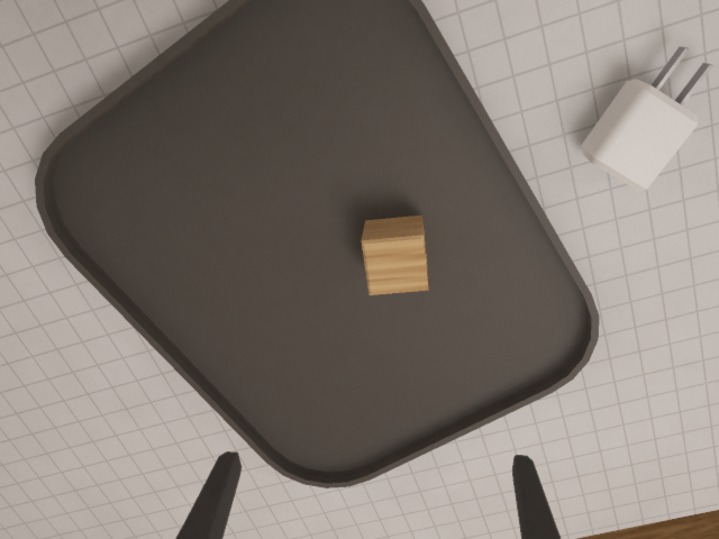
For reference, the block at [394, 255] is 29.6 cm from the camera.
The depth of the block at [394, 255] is 29.6 cm.
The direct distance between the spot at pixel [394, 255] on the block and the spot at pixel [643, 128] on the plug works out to 13.4 cm.
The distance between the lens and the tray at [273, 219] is 32.7 cm.
